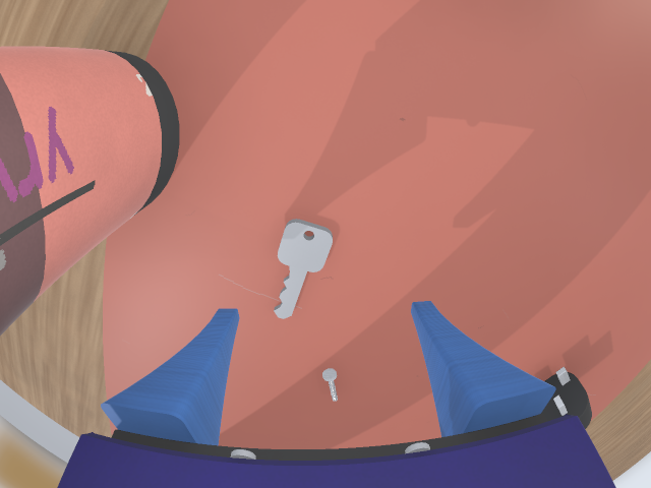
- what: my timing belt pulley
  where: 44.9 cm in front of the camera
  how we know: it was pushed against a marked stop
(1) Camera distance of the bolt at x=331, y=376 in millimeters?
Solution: Measured from the camera, the bolt at x=331, y=376 is 153 millimeters away.
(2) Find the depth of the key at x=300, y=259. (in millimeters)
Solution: The distance between the lens and the key at x=300, y=259 is 127 millimeters.
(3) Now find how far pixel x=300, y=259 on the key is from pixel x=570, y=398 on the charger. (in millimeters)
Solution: Measured point to point, pixel x=570, y=398 on the charger and pixel x=300, y=259 on the key are 188 millimeters apart.
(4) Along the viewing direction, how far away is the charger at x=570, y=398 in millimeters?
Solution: The distance from the camera to the charger at x=570, y=398 is 149 millimeters.
